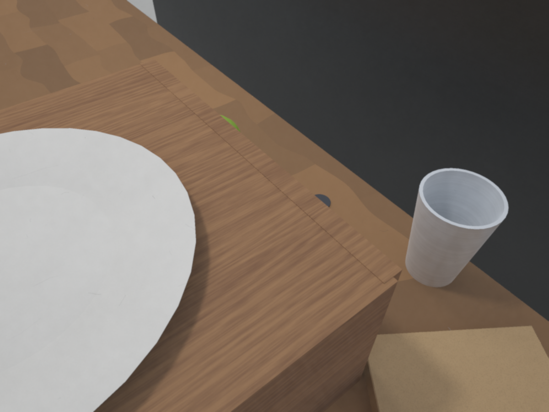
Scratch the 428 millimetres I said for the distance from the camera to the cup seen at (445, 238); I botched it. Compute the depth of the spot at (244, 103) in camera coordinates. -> approx. 628 millimetres
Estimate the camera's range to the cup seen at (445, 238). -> approx. 345 millimetres
